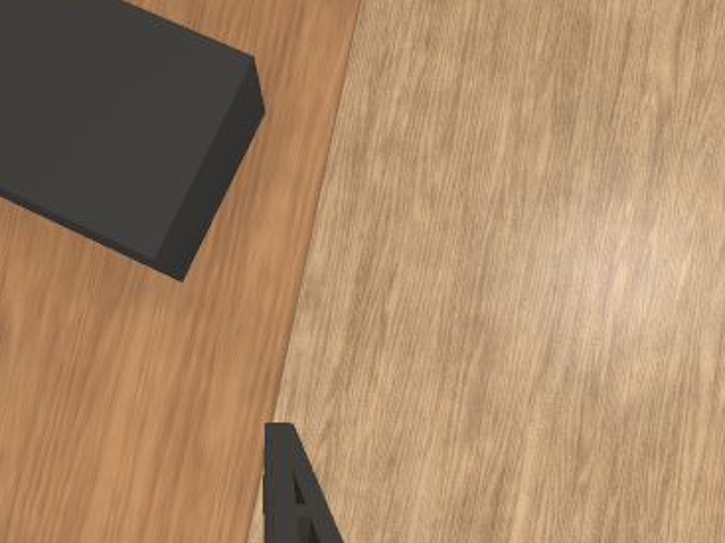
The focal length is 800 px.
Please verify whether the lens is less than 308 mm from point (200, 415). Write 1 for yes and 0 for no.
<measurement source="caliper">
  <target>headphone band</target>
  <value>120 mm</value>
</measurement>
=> 0
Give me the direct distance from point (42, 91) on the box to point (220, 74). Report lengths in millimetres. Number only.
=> 95
